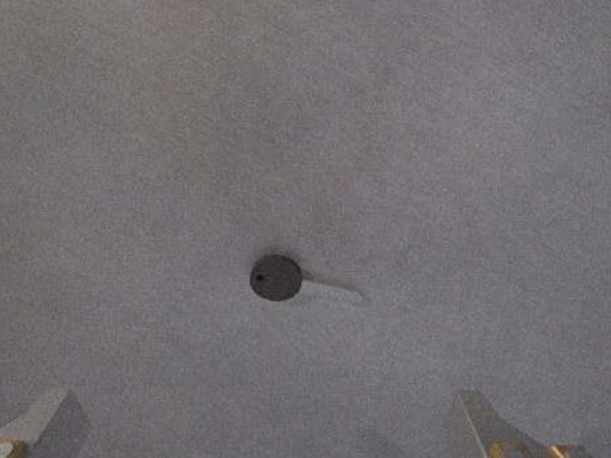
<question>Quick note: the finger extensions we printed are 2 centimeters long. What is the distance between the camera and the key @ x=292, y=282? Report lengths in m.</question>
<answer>0.14 m.</answer>
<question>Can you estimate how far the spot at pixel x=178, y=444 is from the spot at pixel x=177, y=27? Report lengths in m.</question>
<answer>0.221 m.</answer>
